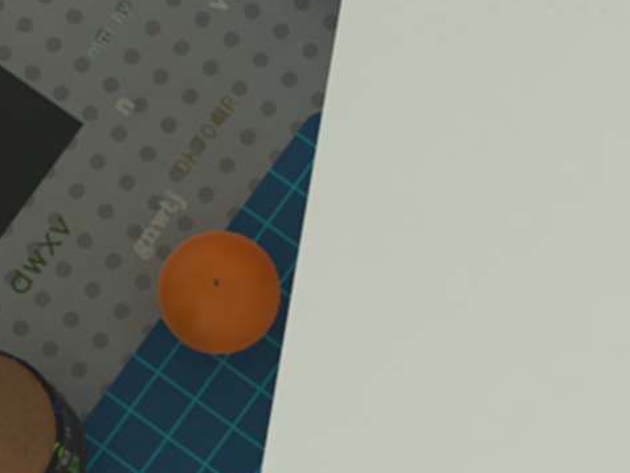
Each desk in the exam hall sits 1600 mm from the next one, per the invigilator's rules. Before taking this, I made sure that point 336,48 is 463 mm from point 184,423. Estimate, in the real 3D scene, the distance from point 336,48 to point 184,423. 463 mm
